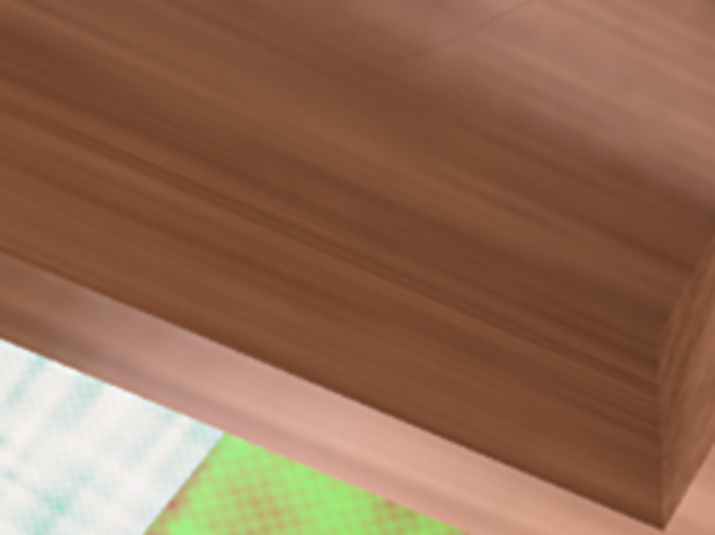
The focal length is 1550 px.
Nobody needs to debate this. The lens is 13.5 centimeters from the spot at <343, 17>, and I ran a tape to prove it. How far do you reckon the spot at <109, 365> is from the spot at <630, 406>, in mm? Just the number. 42
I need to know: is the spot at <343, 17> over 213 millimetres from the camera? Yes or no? No.
